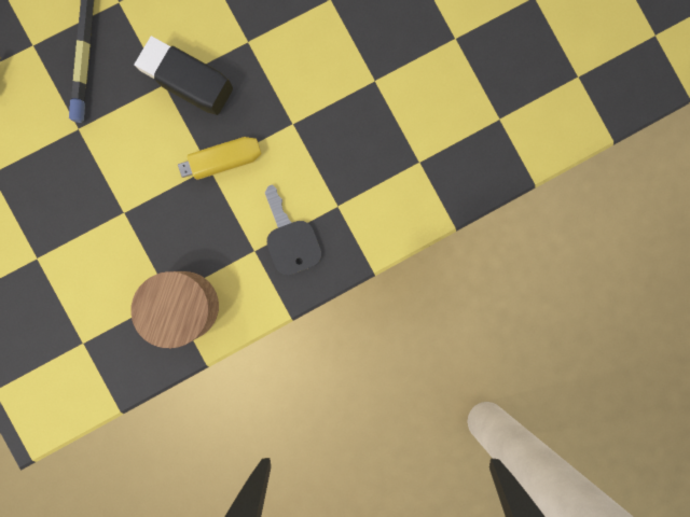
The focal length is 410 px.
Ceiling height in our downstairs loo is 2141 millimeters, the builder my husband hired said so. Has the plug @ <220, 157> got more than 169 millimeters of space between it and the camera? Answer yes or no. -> yes
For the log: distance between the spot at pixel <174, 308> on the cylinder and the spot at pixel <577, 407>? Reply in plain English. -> About 1025 millimeters.
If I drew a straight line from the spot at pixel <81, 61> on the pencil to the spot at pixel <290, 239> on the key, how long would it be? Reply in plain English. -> 152 millimeters
